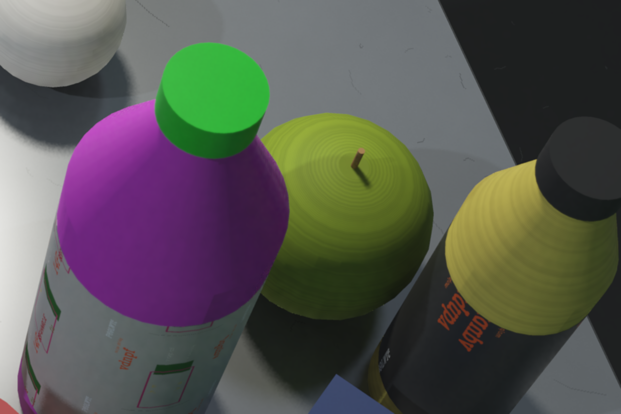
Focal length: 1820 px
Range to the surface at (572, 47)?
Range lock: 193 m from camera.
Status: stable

193 m can't be right. It looks like about 193cm.

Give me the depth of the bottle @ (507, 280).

approximately 57.9cm

